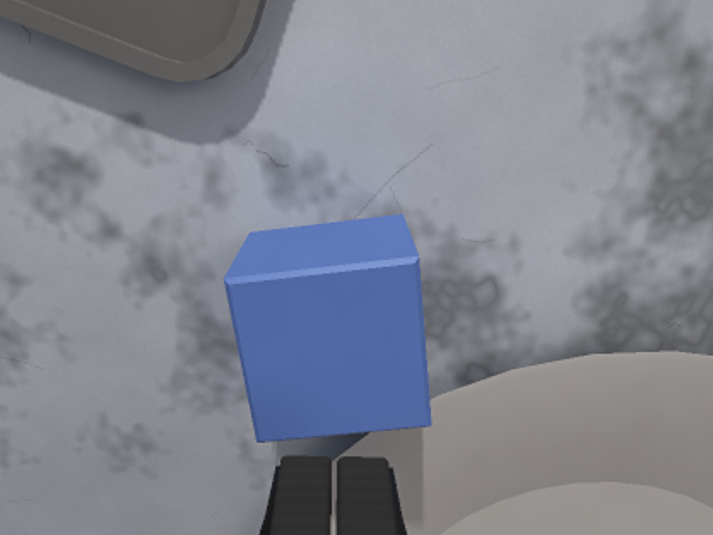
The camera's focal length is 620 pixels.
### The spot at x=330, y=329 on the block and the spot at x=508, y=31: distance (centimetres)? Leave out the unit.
8.9

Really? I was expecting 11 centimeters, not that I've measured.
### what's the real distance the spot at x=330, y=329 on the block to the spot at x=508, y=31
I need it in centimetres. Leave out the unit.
8.9

